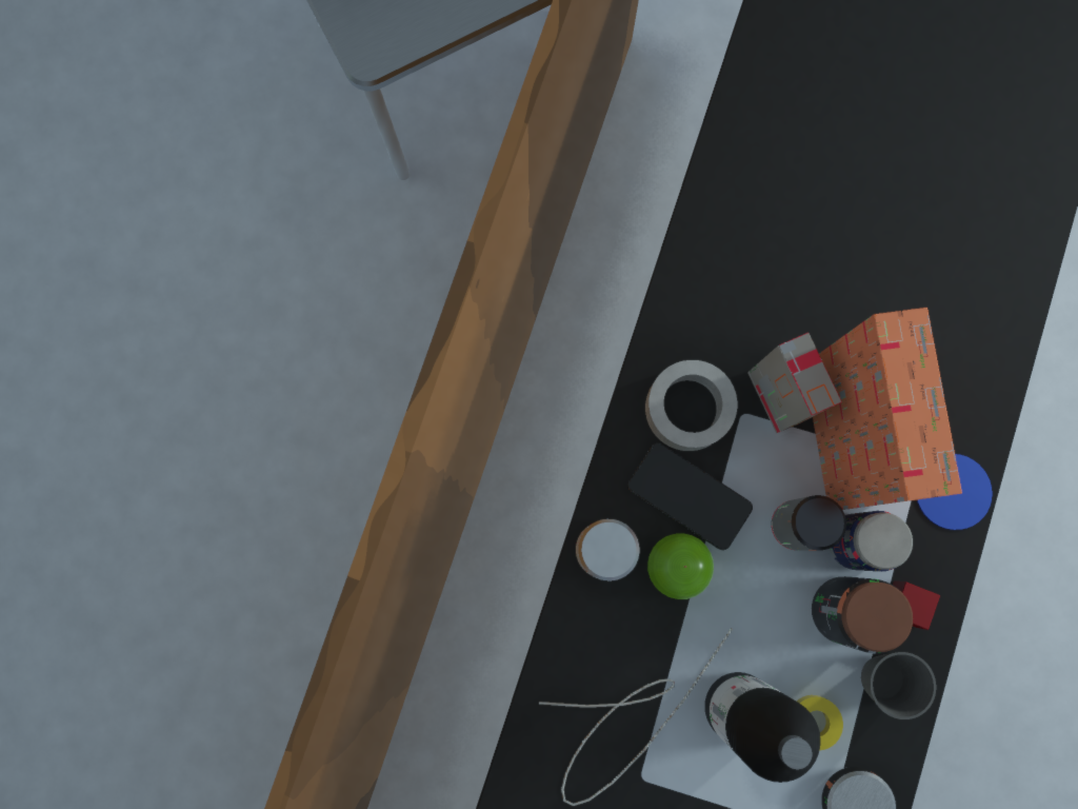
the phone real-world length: 0.15 m.
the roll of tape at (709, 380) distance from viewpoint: 1.36 m.
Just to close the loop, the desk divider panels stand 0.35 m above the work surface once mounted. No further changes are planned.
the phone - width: 0.07 m.
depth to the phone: 1.37 m.
